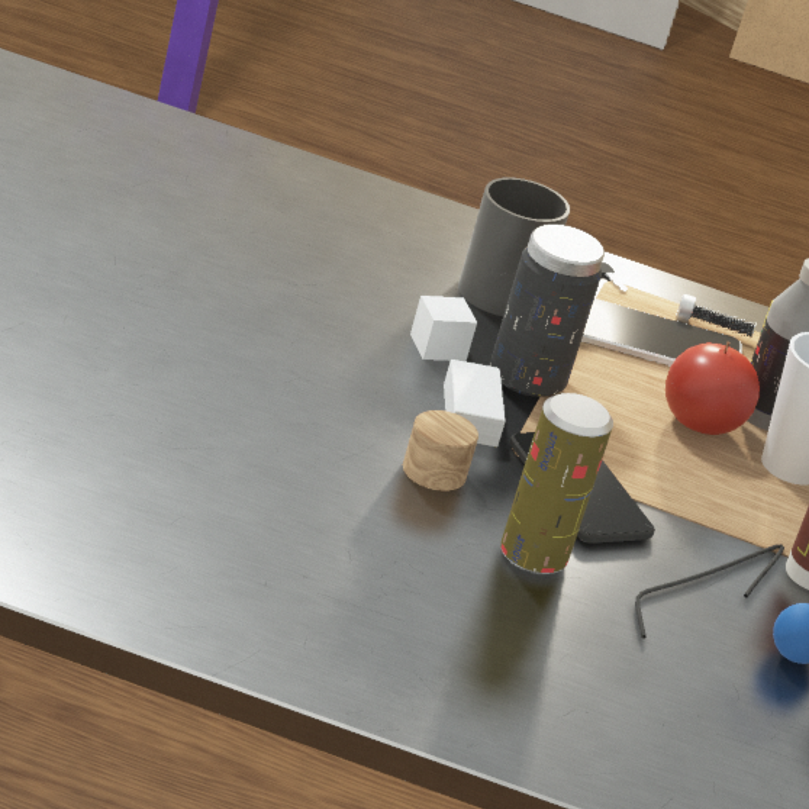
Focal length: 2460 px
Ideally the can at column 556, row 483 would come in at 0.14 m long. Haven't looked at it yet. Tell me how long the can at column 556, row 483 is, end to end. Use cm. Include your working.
Distance: about 181.7 cm
Edges: (529, 572), (584, 396)
Span in pixels = sqrt((584 - 529)^2 + (572 - 396)^2) = 184 px
Real span = distance * span in pixels / focal length = 181.7 * 184 / 2460 = 13.6 cm
